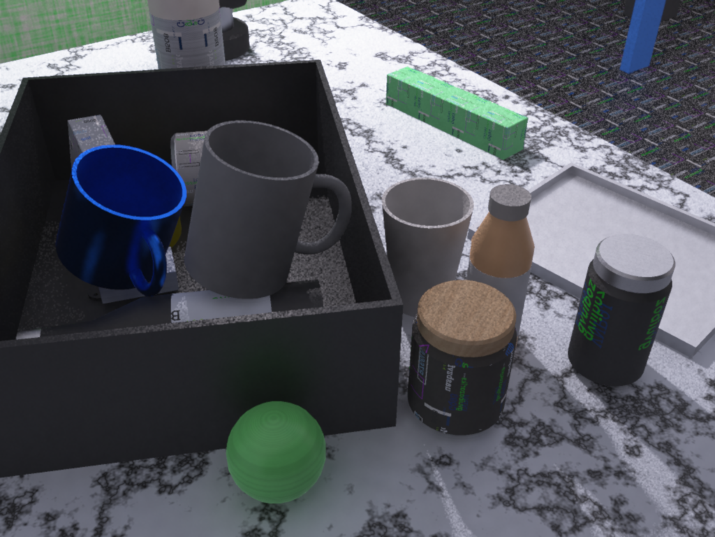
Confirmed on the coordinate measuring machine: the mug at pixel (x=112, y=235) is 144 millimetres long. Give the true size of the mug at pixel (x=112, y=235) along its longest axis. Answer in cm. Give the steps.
Actual size ≈ 14.4 cm (from the question)
Answer: 14.4 cm
